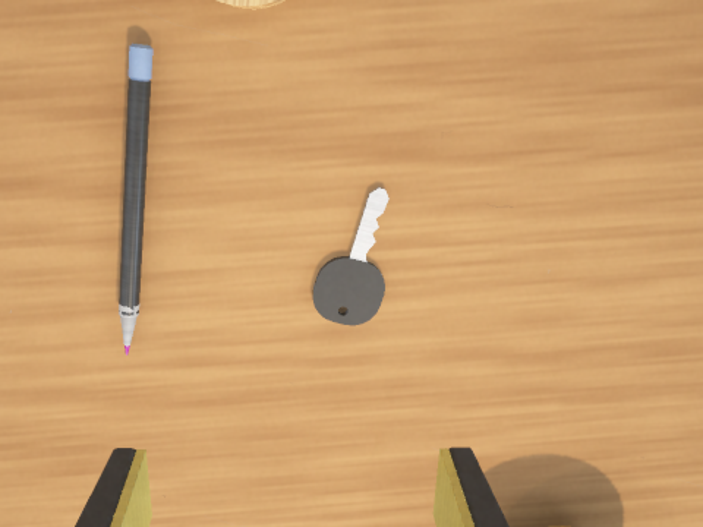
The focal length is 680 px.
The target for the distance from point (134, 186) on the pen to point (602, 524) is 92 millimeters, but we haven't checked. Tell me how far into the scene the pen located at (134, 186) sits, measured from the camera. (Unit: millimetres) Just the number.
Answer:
243
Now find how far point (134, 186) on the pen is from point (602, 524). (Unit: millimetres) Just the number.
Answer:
262
